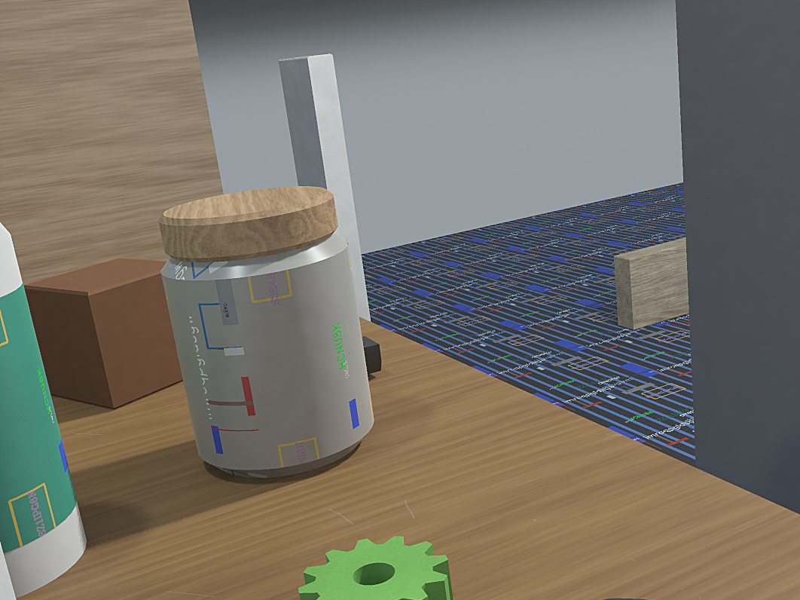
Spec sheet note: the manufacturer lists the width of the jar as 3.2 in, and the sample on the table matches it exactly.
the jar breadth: 3.2 in
